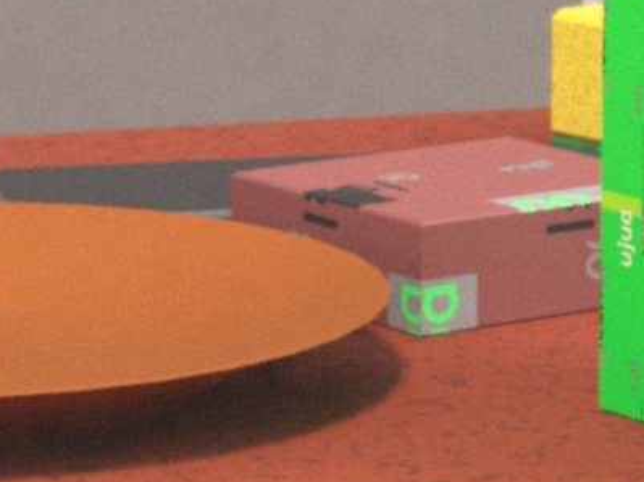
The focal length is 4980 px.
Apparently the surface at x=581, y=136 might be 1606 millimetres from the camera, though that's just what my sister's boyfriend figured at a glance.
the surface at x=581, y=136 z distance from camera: 1343 millimetres
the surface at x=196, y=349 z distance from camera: 1100 millimetres
